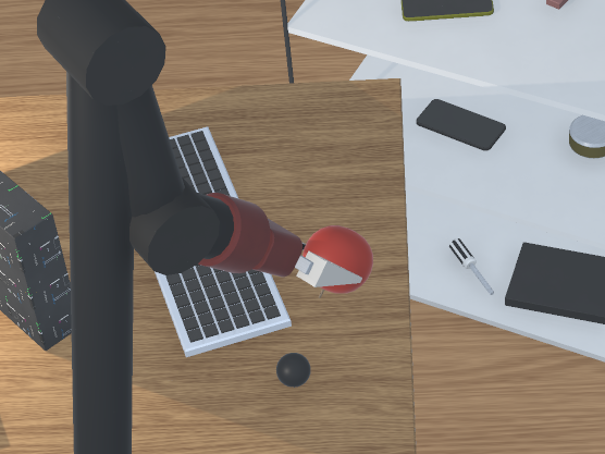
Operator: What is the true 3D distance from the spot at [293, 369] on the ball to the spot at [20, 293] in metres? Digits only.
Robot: 0.33
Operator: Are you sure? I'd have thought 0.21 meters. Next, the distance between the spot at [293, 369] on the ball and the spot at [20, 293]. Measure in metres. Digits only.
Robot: 0.33
